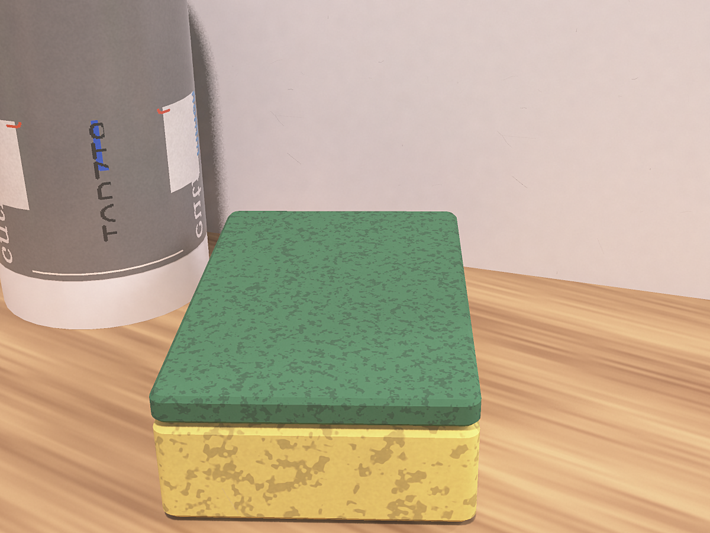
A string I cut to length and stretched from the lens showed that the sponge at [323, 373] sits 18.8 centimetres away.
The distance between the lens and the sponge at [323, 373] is 18.8 centimetres.
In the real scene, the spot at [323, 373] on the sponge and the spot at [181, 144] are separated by 10.4 centimetres, point to point.
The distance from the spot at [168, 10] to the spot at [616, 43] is 12 centimetres.
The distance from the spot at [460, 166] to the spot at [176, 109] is 8.6 centimetres.
